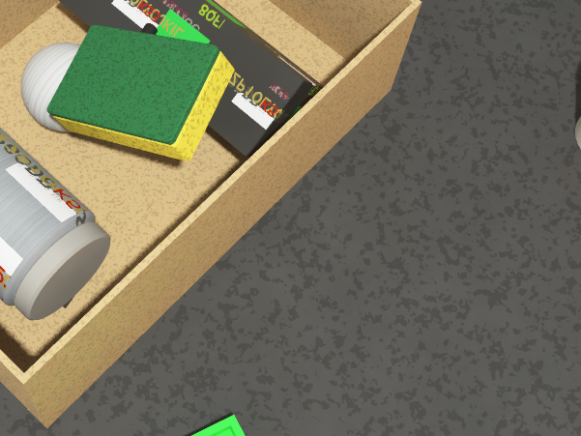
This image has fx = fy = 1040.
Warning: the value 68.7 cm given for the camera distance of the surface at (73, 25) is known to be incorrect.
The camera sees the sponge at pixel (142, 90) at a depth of 67.9 cm.
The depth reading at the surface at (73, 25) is 84.7 cm.
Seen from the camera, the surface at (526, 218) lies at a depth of 81.7 cm.
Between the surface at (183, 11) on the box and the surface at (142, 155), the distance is 11.8 cm.
